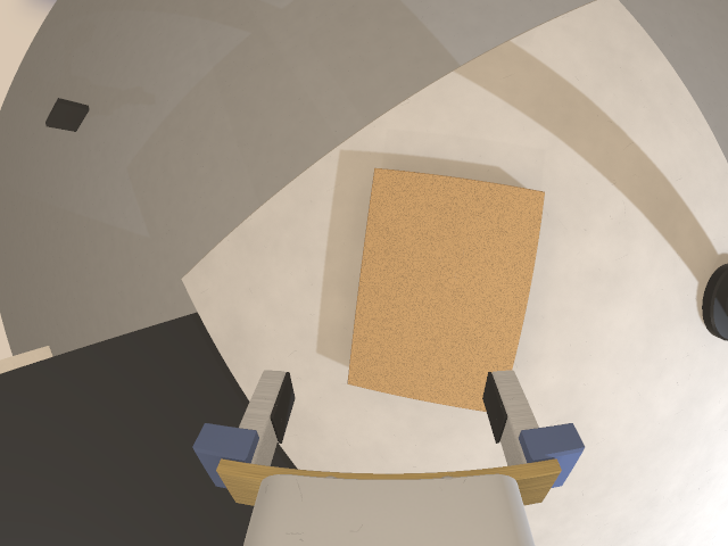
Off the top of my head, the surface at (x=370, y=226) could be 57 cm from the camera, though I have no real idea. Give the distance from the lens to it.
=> 31.4 cm.
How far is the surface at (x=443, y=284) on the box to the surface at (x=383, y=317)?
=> 6.3 cm.
